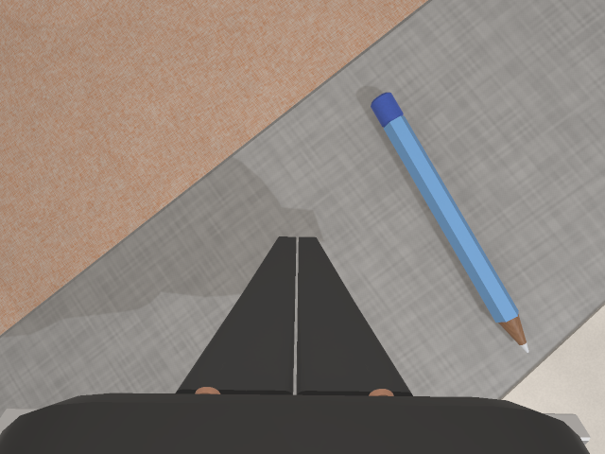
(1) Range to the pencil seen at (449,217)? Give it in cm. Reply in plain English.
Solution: Somewhere near 15.4 centimeters.
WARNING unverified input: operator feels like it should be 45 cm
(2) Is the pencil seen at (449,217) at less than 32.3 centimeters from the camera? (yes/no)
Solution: yes
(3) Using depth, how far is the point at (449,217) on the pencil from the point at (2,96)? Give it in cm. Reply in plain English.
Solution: Roughly 126.6 centimeters in a straight line.
